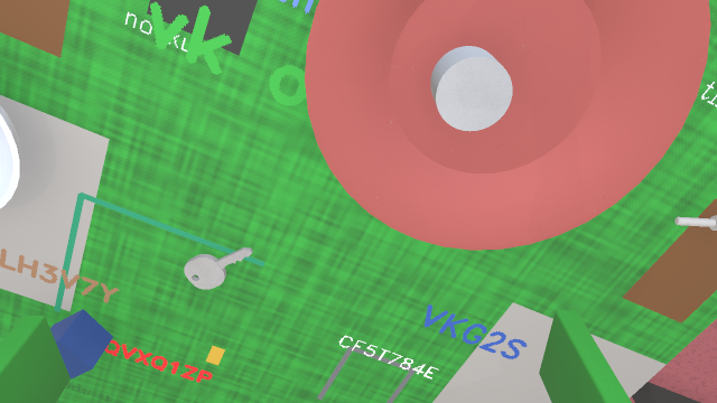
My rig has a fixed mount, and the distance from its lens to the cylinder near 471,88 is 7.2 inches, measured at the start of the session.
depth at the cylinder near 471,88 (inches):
7.2
